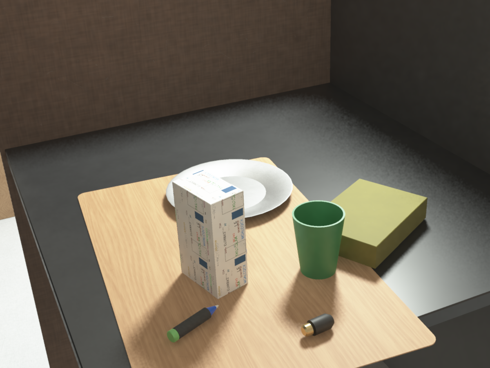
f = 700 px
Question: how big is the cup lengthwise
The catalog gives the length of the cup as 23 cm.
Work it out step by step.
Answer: Real size = 23.0 cm (given)
No estimate is needed, so the answer is 23.0 cm.
